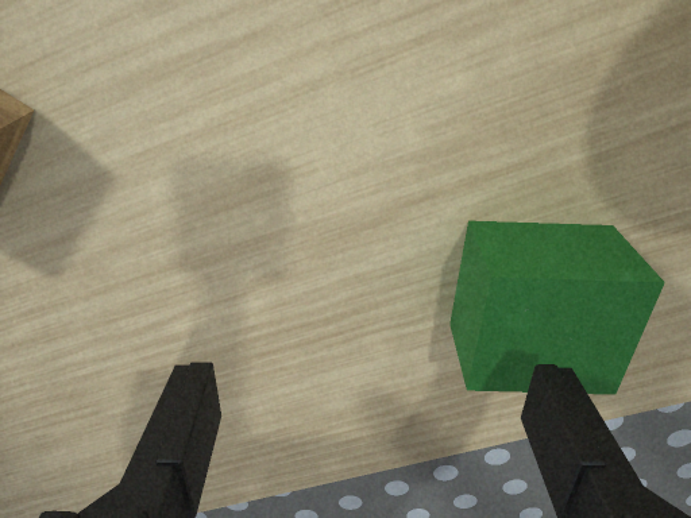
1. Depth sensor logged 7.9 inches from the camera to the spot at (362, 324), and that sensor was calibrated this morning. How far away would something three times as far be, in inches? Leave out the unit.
23.7
